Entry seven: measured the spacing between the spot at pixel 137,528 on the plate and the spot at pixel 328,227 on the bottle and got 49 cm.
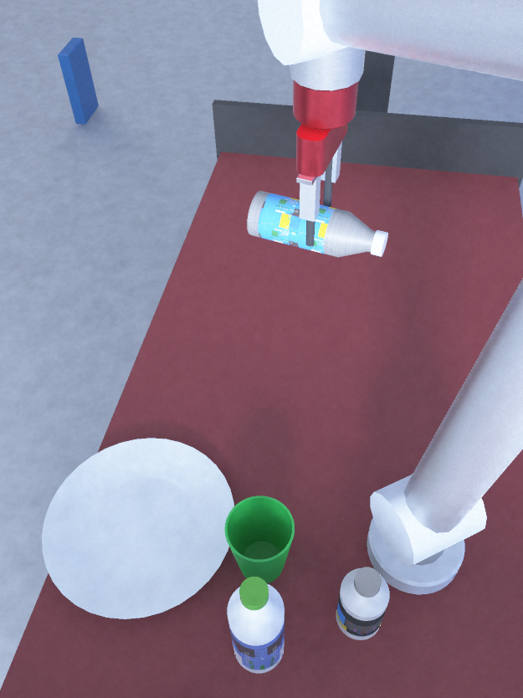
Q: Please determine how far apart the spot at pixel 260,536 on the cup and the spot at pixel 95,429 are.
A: 121.3 cm
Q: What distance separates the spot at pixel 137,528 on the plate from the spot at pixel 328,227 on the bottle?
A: 49 cm
